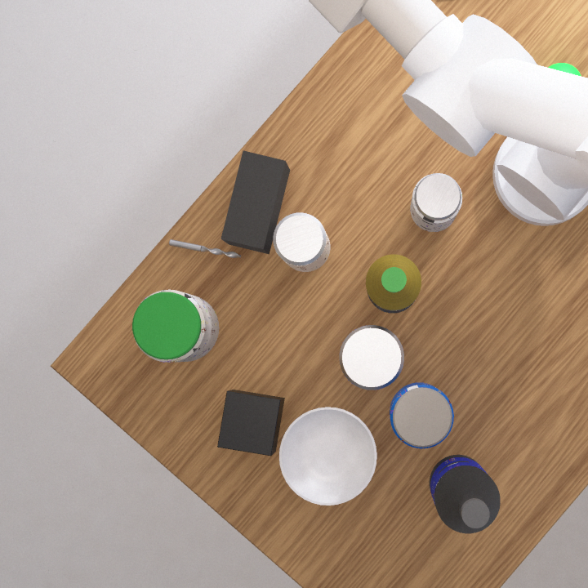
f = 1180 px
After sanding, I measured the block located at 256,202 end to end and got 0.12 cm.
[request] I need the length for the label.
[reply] That 0.12 cm doesn't fit this picture. I'd estimate 0.12m.
